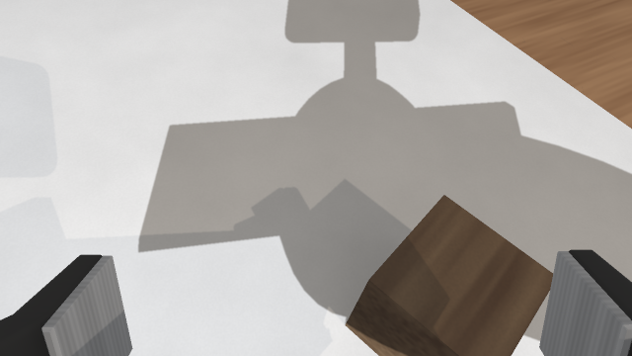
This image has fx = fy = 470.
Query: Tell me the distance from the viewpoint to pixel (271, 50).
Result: Roughly 22.1 centimetres
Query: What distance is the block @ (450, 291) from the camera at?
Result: Roughly 12 centimetres
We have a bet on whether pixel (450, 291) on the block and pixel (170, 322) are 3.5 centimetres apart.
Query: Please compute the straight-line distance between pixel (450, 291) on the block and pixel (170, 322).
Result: Roughly 8.5 centimetres
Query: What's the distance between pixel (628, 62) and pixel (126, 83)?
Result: Roughly 25.7 centimetres
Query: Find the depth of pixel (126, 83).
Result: Roughly 19.9 centimetres
